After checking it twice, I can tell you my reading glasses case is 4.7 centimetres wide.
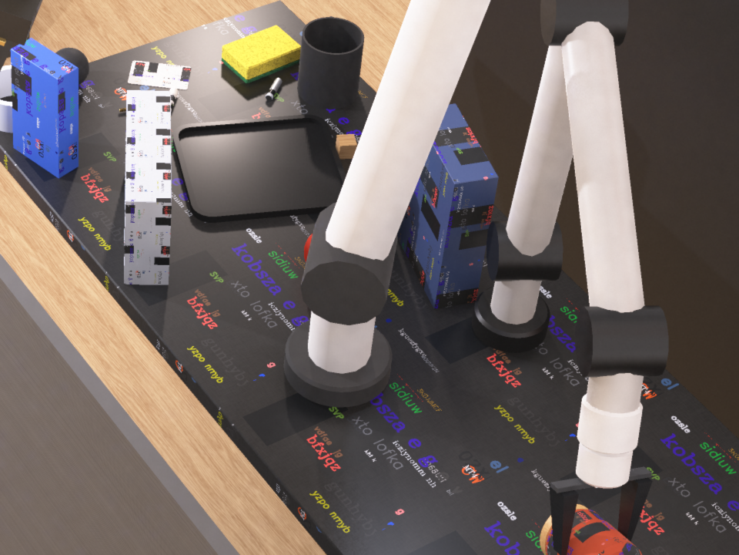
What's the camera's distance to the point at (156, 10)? 465 centimetres.
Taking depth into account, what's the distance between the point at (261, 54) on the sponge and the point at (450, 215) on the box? 56 centimetres.
